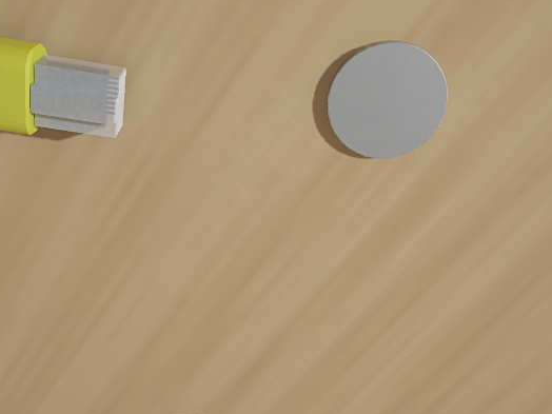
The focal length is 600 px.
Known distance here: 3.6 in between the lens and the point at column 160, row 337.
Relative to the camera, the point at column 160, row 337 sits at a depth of 3.6 in.
